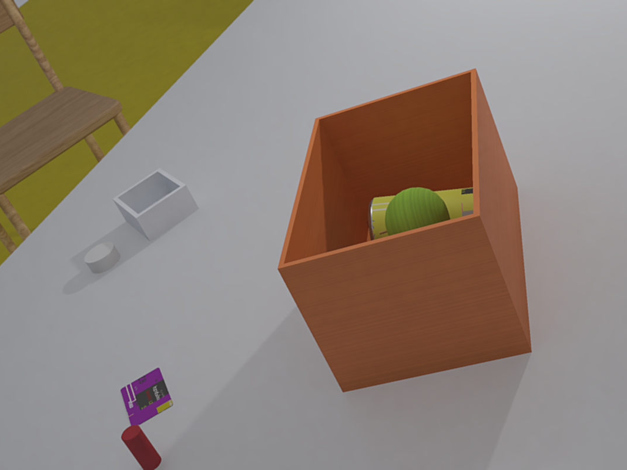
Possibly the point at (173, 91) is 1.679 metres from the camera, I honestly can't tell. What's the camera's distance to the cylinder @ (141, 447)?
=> 1.02 metres
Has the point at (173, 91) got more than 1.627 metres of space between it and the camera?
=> yes
